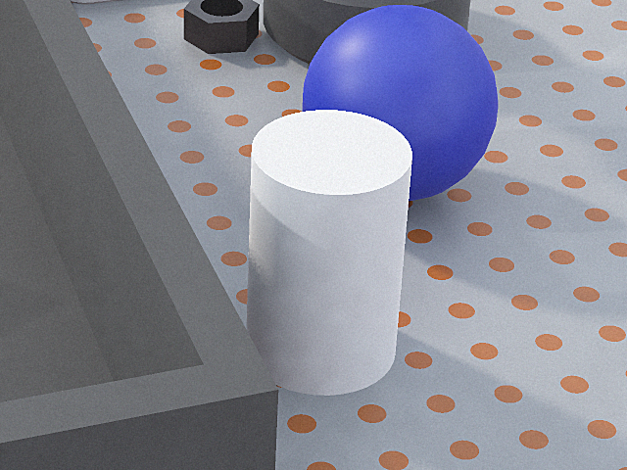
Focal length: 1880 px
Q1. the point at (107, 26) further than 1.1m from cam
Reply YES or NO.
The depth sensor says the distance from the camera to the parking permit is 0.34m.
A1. NO

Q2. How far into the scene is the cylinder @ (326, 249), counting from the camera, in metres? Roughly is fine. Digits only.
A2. 0.52

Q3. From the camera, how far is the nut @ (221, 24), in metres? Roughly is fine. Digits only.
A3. 0.72

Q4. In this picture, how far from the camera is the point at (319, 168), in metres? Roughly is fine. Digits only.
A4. 0.52

